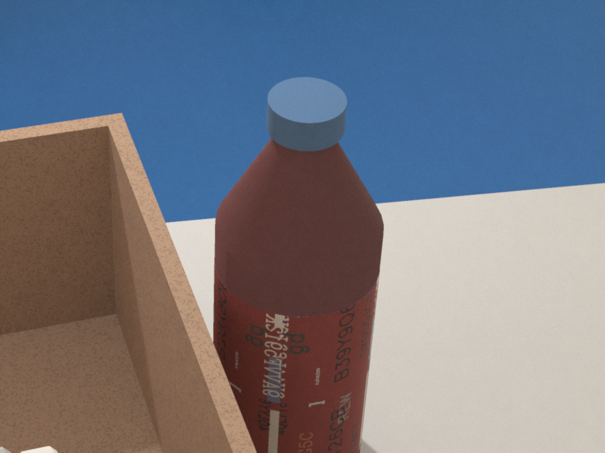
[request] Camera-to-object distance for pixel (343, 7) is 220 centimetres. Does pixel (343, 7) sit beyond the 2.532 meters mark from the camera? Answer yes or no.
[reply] no
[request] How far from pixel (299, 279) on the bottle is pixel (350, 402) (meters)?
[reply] 0.084 meters
